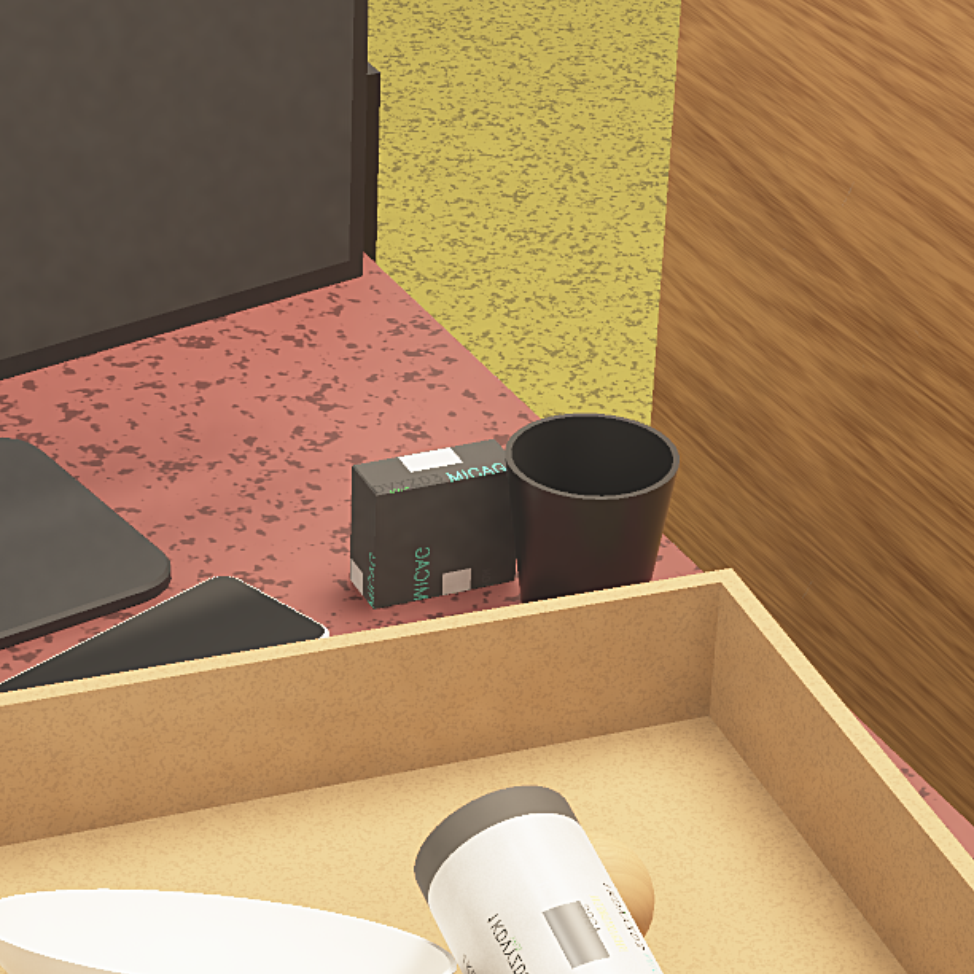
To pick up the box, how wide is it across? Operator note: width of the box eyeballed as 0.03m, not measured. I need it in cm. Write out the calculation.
Distance from the camera ≈ 168.2 cm
Edges: (351, 539), (509, 509)
Apparent size = √((509 − 351)² + (539 − 509)²) = 161 px
Focal length ≈ 3520 px
Actual size = distance from the camera × apparent size ÷ focal length = 168.2 × 161 ÷ 3520 = 7.7 cm
